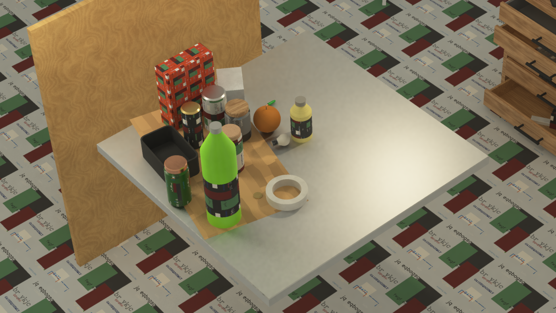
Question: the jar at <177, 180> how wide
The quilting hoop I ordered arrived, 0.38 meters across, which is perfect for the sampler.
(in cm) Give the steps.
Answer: Depth ≈ 338.0 cm
Opposite edges: (165, 182), (189, 179)
Apparent size = √((189 − 165)² + (182 − 179)²) = 24 px
Focal length ≈ 1330 px
Real size = depth × apparent size / focal length = 338.0 × 24 / 1330 = 6.1 cm
